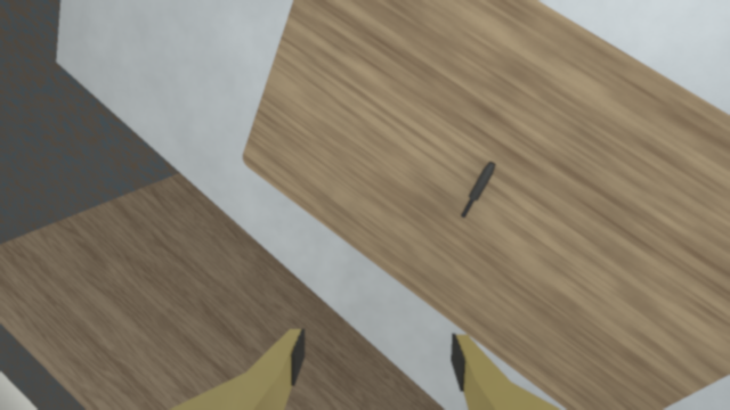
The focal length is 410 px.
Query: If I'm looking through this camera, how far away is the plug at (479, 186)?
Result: About 28.9 cm from the camera.
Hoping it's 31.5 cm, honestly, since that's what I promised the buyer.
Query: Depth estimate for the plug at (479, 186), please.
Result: Approximately 28.9 cm.
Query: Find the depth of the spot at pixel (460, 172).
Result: It's 30 cm away.
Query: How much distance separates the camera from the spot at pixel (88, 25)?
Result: 41.2 cm from the camera.
